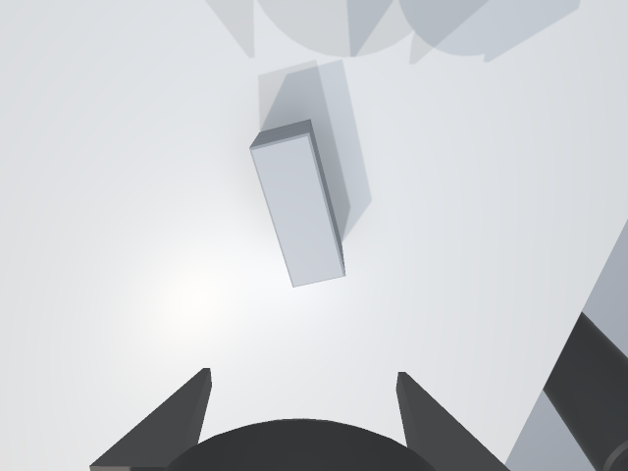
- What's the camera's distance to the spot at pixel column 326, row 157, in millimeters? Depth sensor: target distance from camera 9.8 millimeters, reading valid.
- That 9.8 millimeters doesn't fit this picture. I'd estimate 286 millimeters.
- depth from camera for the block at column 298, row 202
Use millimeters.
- The depth is 246 millimeters.
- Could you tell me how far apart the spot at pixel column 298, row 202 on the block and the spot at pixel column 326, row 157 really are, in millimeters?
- It's about 54 millimeters.
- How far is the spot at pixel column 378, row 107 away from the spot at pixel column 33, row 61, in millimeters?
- Roughly 211 millimeters.
